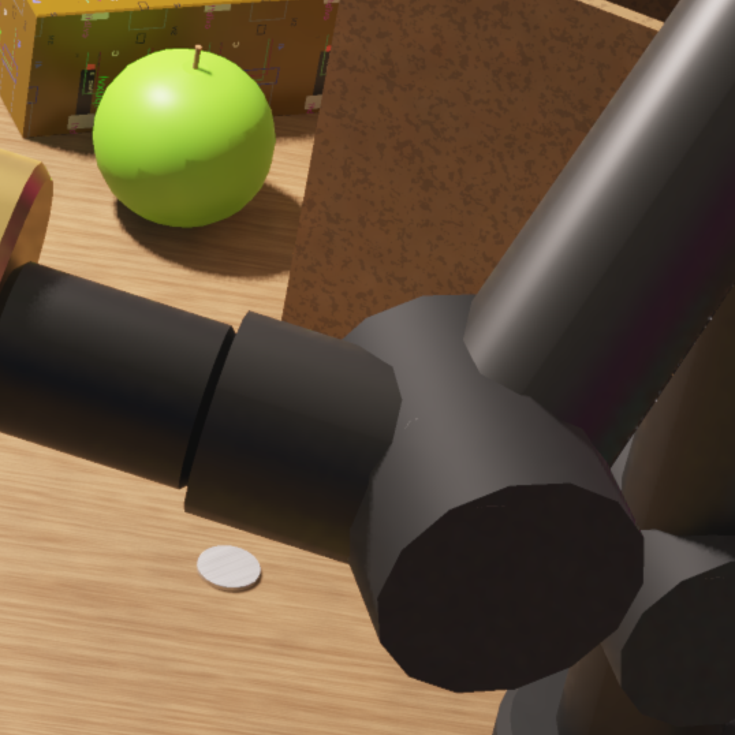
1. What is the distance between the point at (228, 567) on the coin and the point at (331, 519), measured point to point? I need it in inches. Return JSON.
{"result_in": 14.4}
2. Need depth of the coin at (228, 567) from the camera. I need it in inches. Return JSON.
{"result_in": 48.8}
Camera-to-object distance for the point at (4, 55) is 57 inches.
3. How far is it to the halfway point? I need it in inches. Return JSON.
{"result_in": 28.5}
